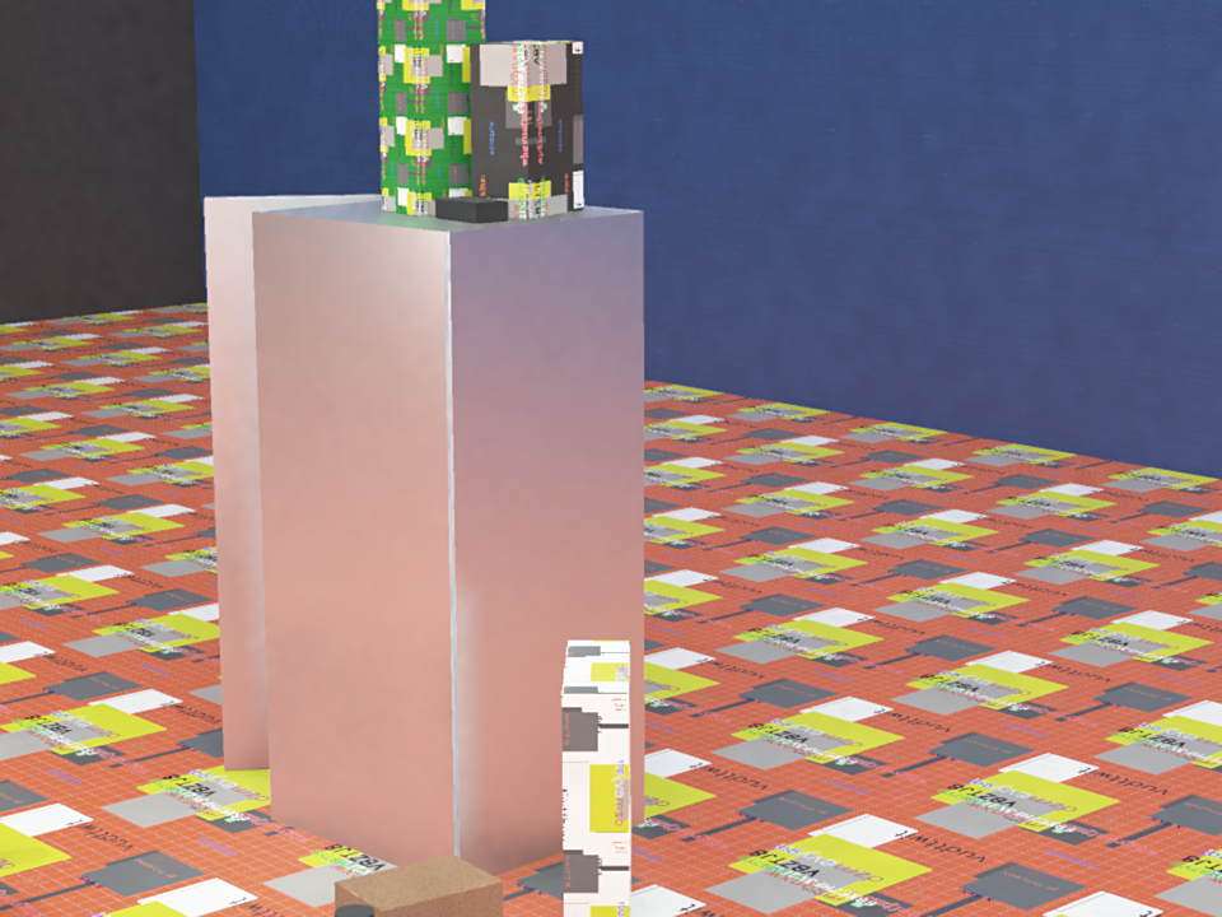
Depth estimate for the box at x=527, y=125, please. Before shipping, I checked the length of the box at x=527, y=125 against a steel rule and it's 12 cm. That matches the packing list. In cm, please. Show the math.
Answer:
Physical span ≈ 12.0 cm, as given
Edges: (526, 41), (526, 218)
Span in the image = 218 - 41 = 177 px
Focal length ≈ 2510 px
Depth = focal length * physical span / span in the image = 2510 * 12.0 / 177 = 170.2 cm
